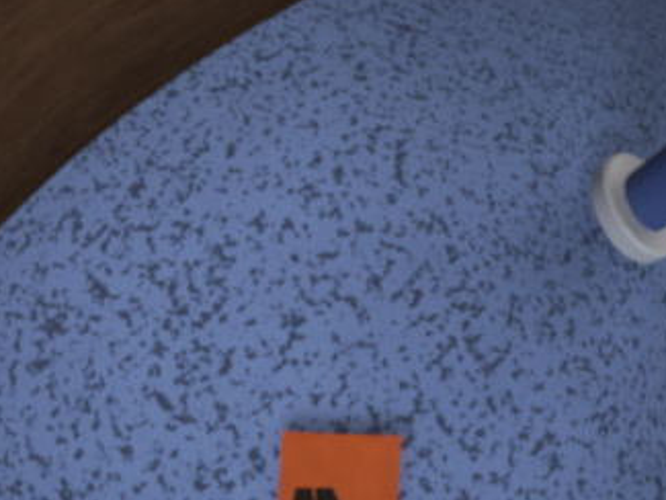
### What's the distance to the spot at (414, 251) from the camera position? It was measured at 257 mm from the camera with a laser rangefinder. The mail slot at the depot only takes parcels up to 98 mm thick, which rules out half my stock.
257 mm

